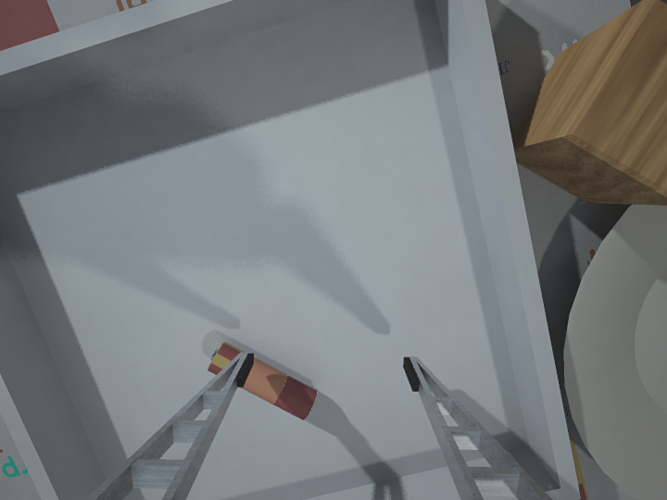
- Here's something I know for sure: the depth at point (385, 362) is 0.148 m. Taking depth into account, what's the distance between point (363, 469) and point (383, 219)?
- Straight line: 0.113 m.
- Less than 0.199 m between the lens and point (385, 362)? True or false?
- True
